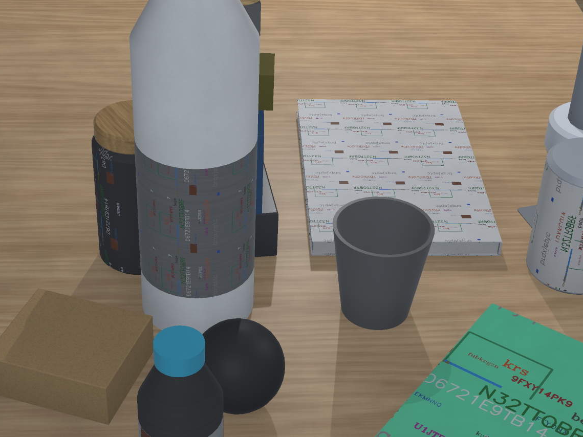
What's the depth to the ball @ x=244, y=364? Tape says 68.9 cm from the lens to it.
68.9 cm.
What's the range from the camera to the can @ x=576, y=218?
79.5 cm.
